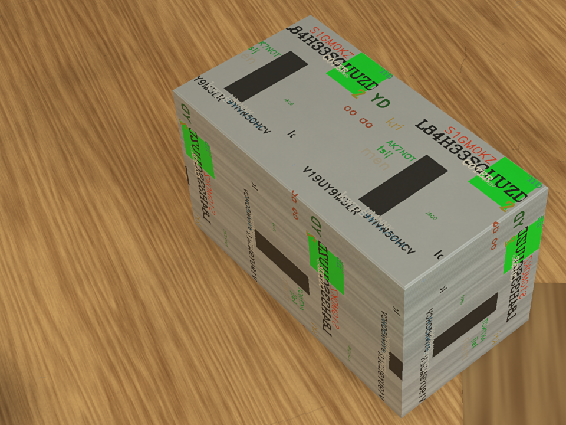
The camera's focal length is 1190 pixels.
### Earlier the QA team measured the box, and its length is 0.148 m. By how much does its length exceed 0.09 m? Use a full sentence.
That would be 0.058 m.

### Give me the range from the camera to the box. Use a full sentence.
In camera coordinates, the box has a depth of 0.396 m.

